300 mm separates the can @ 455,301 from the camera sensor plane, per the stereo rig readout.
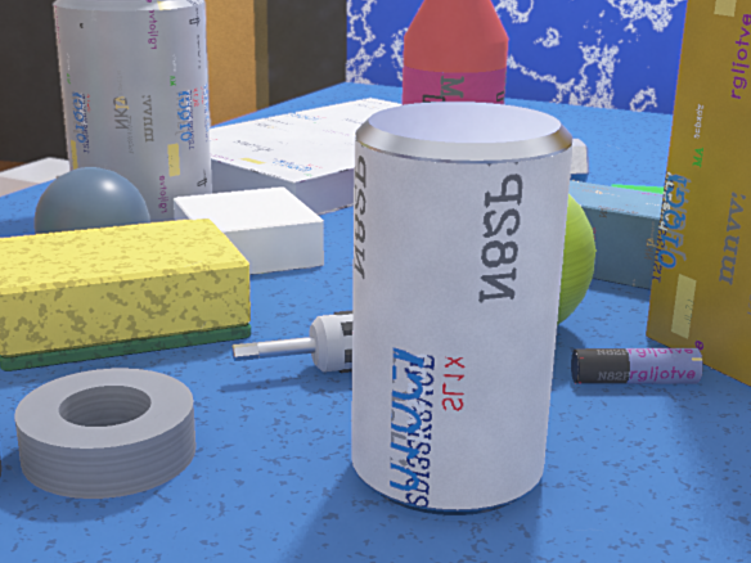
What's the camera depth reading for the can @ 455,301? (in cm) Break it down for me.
Depth ~ 30.0 cm (as stated)
So the depth is 30.0 cm.
